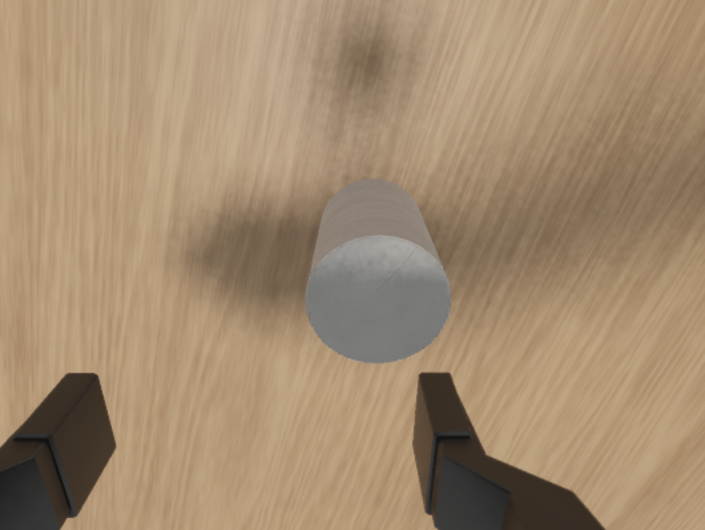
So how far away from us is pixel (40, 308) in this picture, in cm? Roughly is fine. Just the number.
24
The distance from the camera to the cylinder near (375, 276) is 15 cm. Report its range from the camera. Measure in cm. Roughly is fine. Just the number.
15
